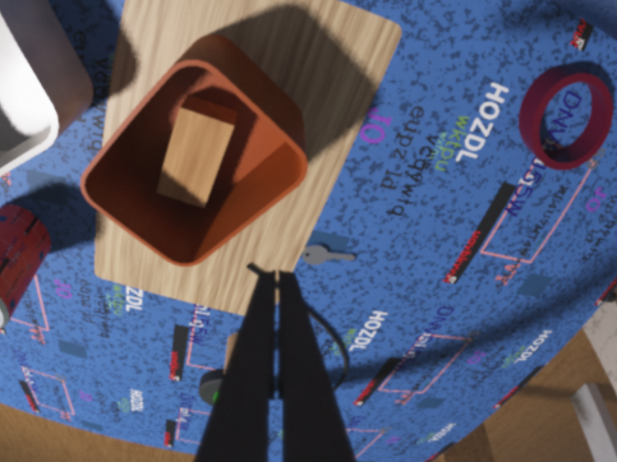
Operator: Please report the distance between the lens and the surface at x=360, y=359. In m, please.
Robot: Roughly 0.517 meters
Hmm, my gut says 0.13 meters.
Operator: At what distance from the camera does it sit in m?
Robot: Roughly 0.517 meters
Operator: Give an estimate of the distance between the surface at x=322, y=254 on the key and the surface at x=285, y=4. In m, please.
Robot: Roughly 0.228 meters
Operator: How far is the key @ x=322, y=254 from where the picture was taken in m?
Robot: Roughly 0.397 meters
